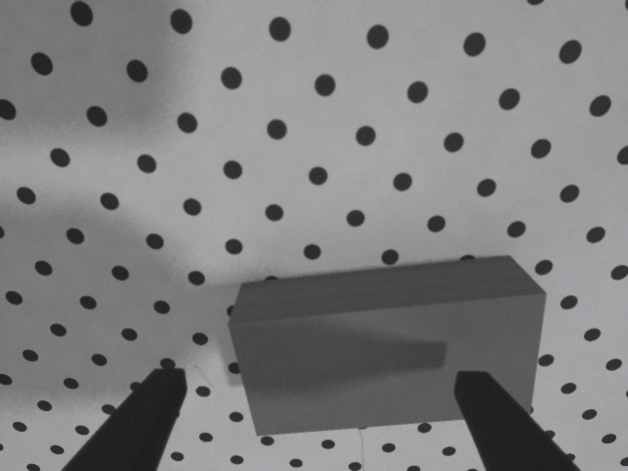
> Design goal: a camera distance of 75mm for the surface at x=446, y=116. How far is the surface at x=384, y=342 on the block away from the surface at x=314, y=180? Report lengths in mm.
44mm.
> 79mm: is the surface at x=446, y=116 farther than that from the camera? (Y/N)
Y.
